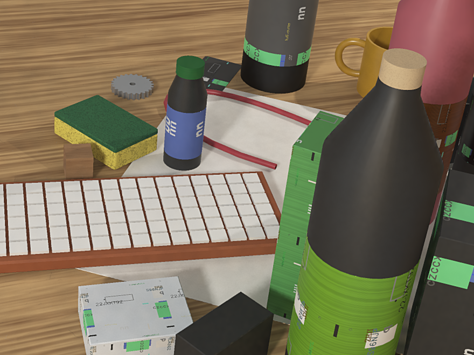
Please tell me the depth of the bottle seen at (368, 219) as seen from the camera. About 650 millimetres from the camera.
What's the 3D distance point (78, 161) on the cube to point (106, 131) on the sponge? ~61 millimetres
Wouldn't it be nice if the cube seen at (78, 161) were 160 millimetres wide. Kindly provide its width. Around 30 millimetres, I'd say.
